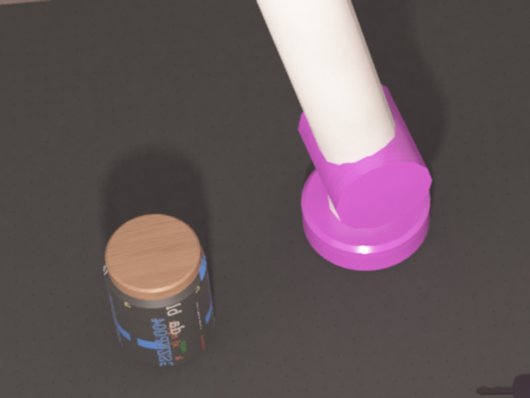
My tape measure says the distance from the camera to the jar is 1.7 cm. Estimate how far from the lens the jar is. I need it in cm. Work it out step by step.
1.7 cm can't be right, so I'll go by the picture.
Real span ≈ 8.4 cm
Opposite edges: (109, 298), (209, 281)
Apparent span = sqrt((209 - 109)^2 + (298 - 281)^2) = 101 px
Focal length ≈ 2080 px
Depth = focal length * real span / apparent span = 2080 * 8.4 / 101 = 173.0 cm
